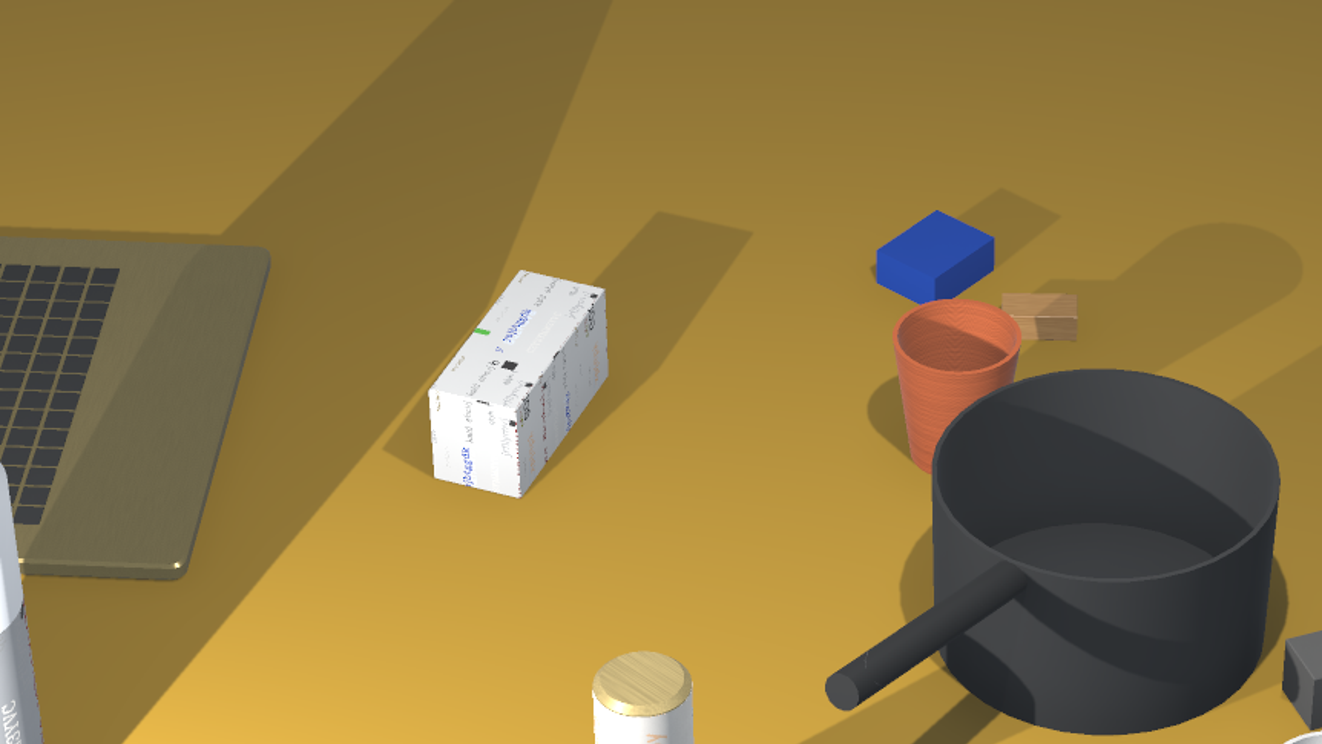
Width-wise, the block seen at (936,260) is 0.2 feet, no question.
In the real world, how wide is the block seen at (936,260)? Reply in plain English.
0.2 feet
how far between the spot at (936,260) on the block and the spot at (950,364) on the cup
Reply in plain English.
Straight line: 0.4 feet.
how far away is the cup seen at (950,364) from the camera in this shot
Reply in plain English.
8.4 feet from the camera.
